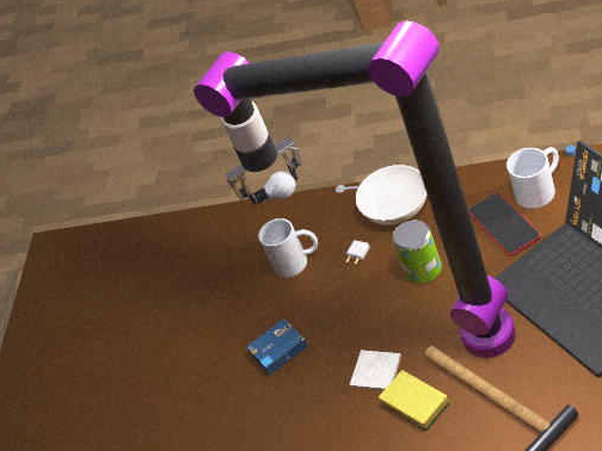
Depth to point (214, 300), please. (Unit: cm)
262
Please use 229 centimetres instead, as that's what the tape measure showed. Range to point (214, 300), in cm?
229
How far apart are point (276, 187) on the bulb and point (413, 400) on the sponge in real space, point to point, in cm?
40
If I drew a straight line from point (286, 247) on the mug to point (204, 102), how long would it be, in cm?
42
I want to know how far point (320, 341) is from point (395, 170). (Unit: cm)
36
